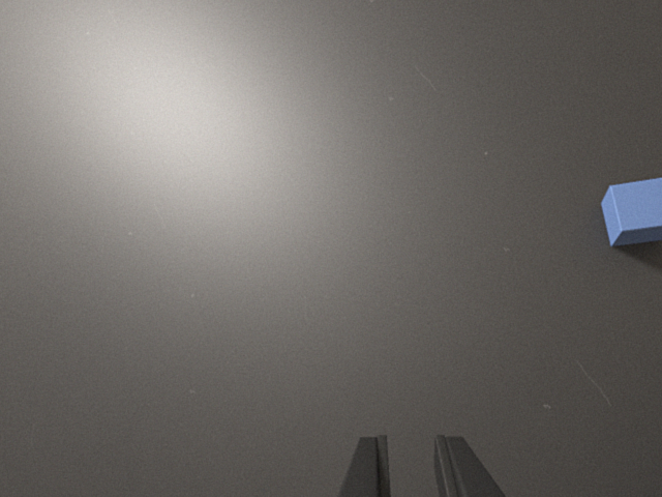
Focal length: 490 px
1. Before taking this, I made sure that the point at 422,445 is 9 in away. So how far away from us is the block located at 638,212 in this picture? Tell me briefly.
8.1 in from the camera.
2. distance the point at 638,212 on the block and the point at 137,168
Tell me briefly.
11.6 in
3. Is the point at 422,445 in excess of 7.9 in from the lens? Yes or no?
yes
